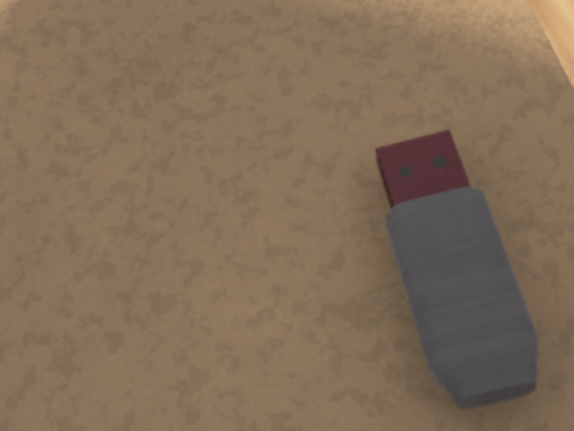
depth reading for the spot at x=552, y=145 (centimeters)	14
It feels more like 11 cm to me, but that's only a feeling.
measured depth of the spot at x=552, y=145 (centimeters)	14
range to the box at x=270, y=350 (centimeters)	13
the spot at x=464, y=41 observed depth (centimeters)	16
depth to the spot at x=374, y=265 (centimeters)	14
